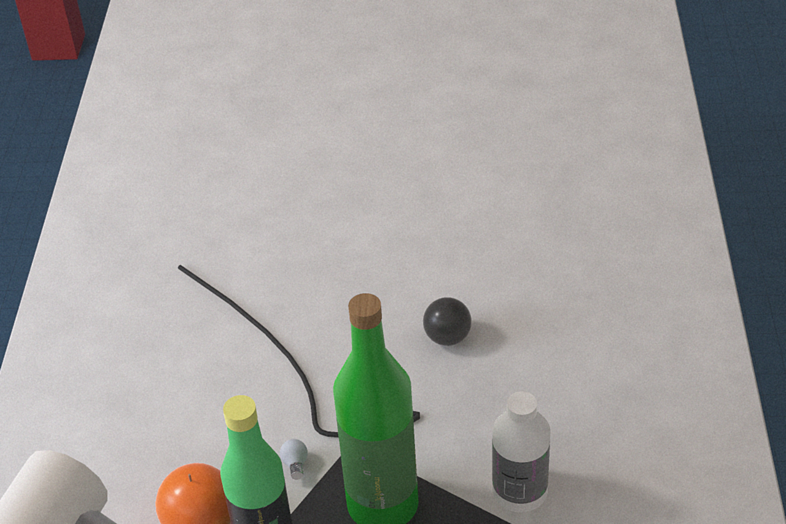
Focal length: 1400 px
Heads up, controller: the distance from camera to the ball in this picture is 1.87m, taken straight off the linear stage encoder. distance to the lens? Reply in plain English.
From what you told me, 1.87m.
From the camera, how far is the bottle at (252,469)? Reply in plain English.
1.54m.
